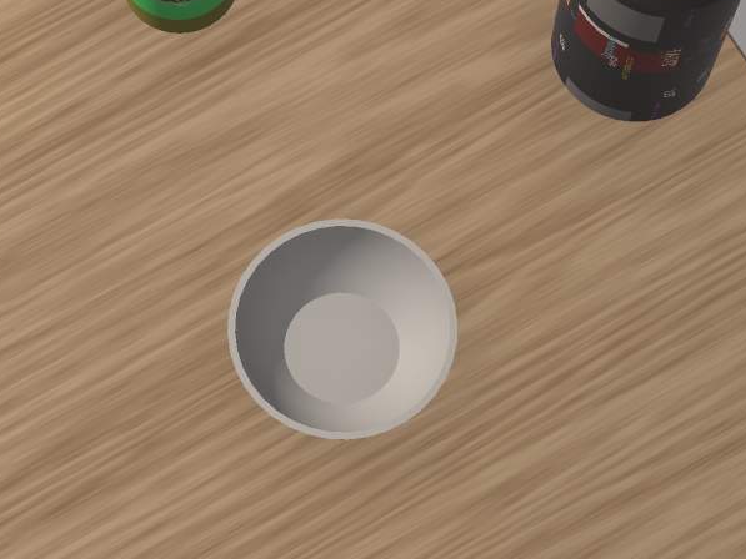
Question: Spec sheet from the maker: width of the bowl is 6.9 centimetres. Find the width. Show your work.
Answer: Physical span ≈ 6.9 cm (given)
There's nothing to calculate: the width is 6.9 cm.
